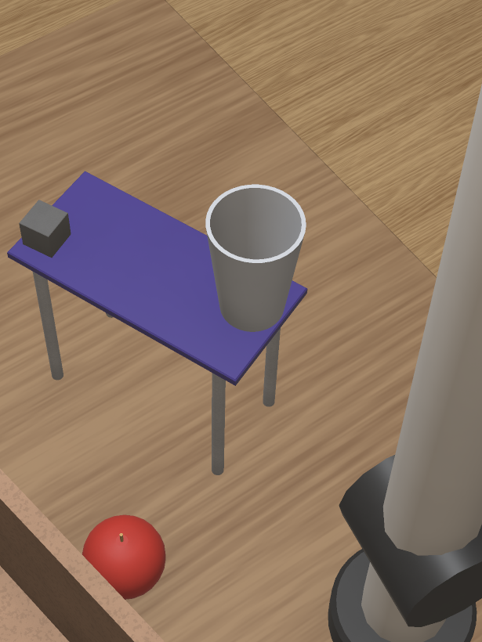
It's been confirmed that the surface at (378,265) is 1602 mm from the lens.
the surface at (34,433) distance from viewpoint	1461 mm
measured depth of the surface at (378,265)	1602 mm
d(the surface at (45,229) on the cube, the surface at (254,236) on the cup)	209 mm
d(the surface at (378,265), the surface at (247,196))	423 mm
